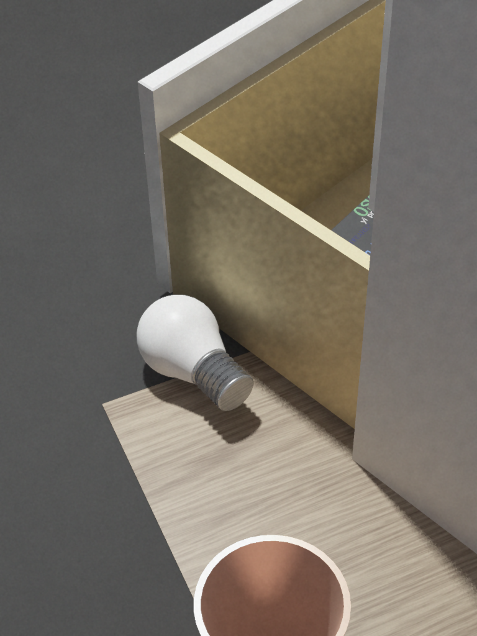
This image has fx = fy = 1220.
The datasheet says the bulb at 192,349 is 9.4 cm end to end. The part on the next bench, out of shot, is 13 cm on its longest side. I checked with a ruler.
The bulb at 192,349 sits 85.2 cm from the camera.
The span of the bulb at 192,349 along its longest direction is 9.4 cm.
